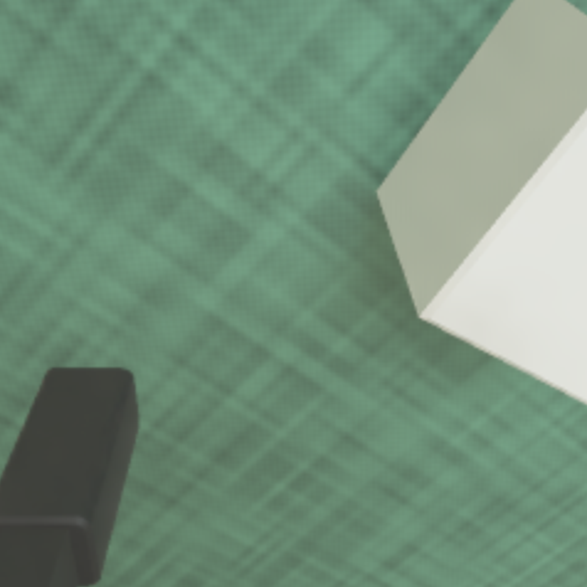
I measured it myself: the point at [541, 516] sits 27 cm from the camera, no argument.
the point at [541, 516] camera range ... 27 cm
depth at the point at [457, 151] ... 17.4 cm
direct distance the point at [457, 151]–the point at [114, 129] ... 7.7 cm
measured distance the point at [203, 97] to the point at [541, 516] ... 17.4 cm
